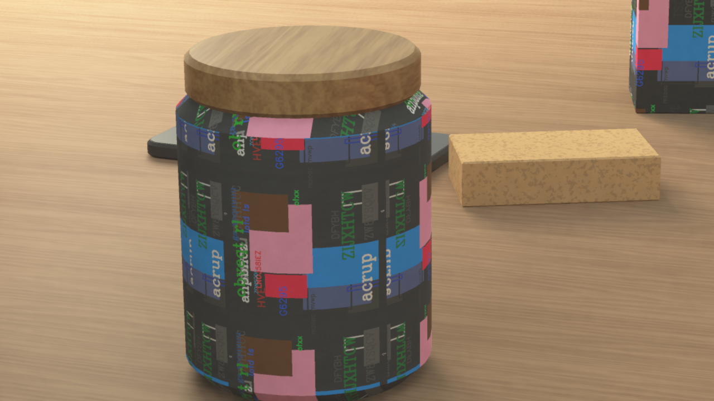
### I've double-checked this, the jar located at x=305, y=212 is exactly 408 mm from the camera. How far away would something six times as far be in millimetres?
2448 mm

